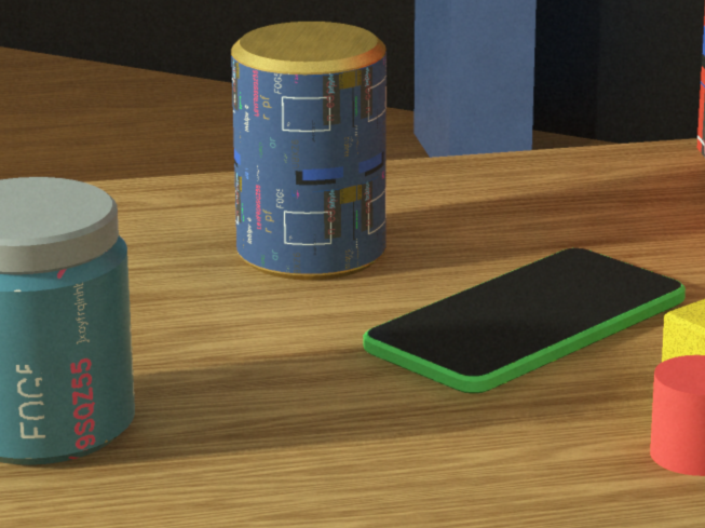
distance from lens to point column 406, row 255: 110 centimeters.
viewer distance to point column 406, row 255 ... 110 centimeters
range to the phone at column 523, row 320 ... 100.9 centimeters
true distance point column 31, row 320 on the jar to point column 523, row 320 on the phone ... 23.8 centimeters
